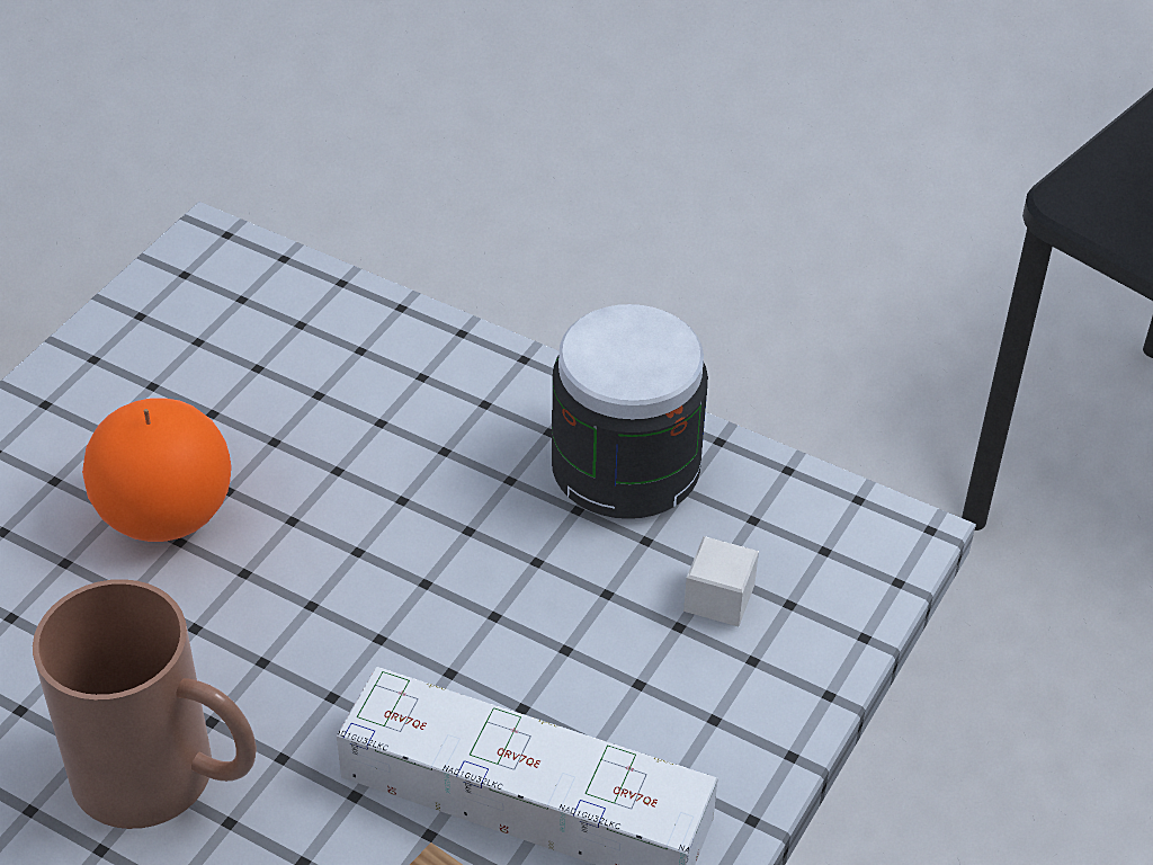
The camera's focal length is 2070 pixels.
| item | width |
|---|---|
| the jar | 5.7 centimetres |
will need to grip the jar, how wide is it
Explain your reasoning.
True size = 5.7 cm (given)
No estimate is needed, so the answer is 5.7 cm.
